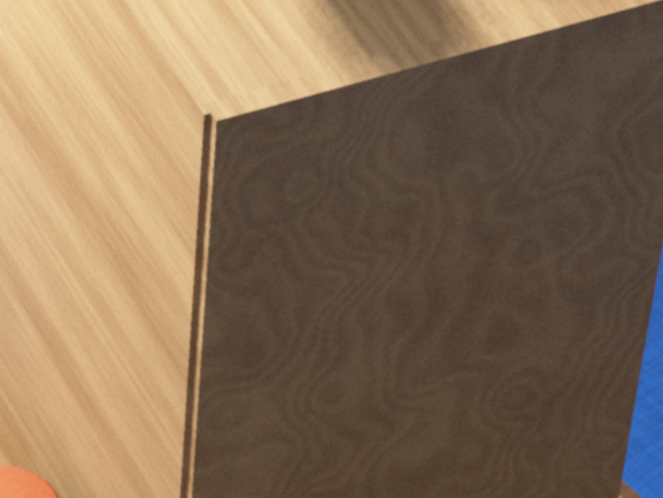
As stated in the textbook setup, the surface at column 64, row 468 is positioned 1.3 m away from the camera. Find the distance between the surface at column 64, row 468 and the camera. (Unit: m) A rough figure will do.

1.3

